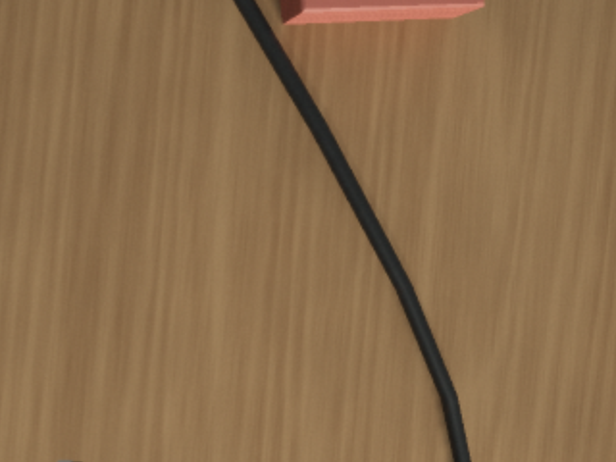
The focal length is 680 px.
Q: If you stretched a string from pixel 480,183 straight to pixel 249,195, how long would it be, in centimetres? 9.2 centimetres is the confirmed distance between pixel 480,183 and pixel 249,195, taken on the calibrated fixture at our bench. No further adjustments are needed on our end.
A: 9.2
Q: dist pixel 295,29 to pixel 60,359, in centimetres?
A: 13.4
